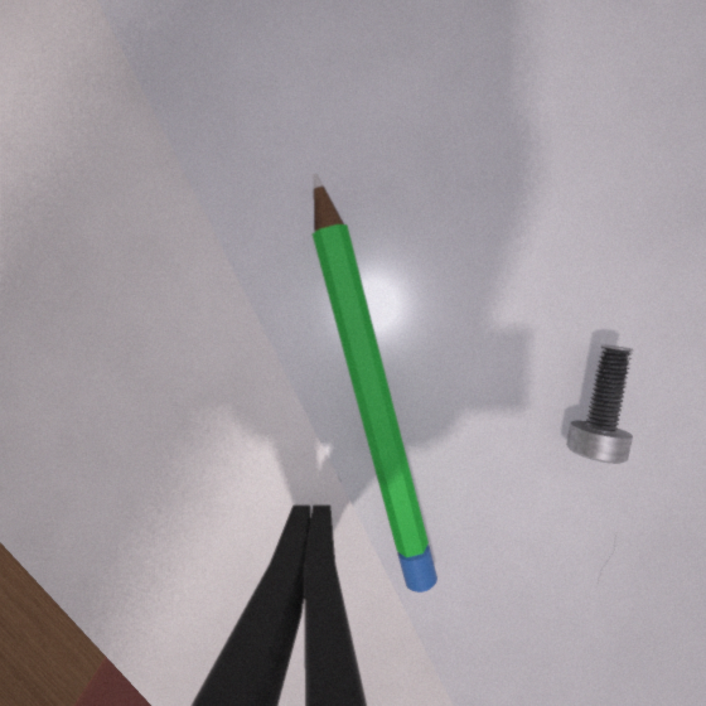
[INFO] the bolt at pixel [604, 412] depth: 11.7 centimeters.
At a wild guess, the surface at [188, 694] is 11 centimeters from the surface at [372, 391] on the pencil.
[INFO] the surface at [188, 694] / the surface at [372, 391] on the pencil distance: 11.7 centimeters.
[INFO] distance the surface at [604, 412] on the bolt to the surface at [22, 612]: 119 centimeters.
